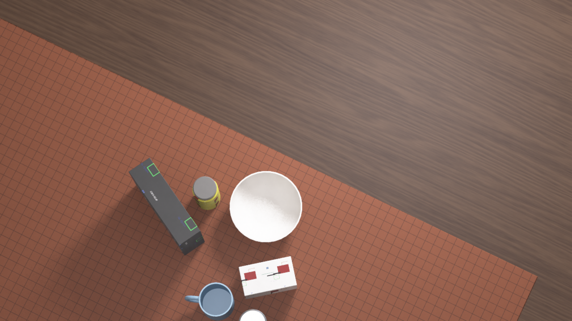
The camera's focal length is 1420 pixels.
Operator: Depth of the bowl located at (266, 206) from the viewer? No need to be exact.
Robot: 346 cm
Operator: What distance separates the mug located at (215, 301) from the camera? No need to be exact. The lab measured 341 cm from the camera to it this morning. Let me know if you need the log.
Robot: 341 cm
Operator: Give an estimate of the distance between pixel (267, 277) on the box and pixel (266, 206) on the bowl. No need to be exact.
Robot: 19 cm
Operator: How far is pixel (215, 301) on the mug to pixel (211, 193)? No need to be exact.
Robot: 27 cm
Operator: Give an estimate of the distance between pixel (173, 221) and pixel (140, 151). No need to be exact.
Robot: 28 cm
